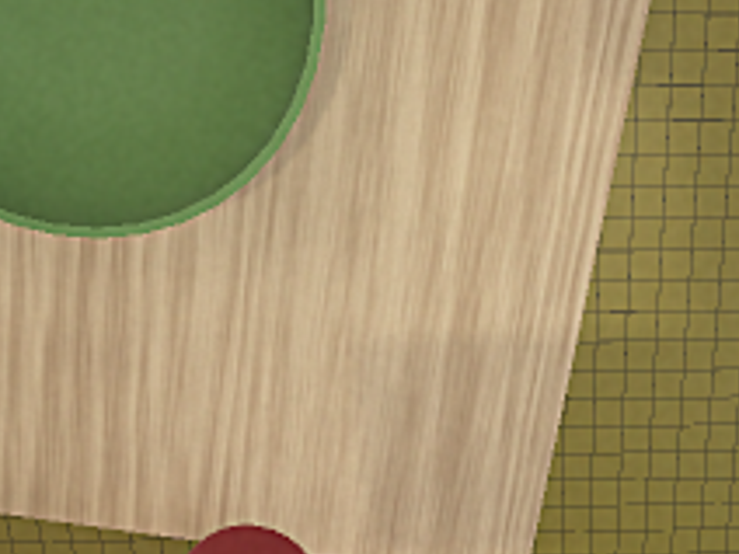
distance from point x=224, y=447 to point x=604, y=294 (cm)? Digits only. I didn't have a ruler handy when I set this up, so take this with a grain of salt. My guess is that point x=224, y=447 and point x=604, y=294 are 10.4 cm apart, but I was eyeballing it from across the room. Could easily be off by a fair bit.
14.3
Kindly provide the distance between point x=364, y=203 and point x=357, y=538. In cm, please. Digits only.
12.1
